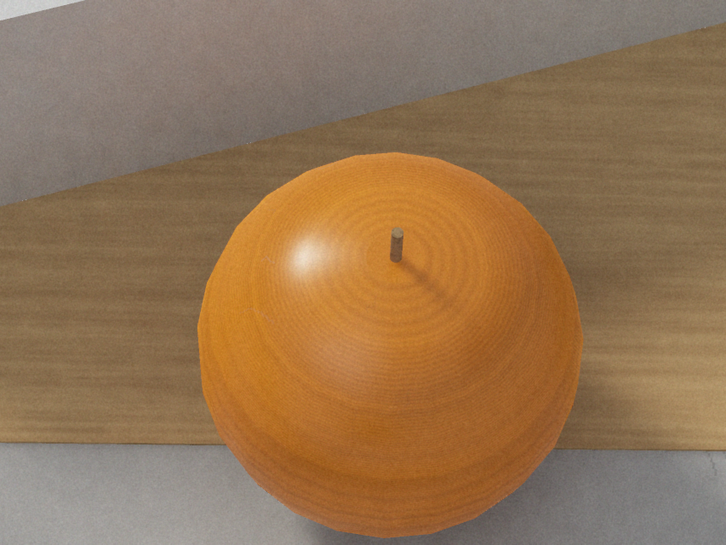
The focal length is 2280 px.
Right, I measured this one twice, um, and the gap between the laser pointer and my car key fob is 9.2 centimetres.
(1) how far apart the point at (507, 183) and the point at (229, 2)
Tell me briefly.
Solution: Approximately 9.2 centimetres.
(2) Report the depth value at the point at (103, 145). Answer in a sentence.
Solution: The camera is 55.1 centimetres from the point at (103, 145).
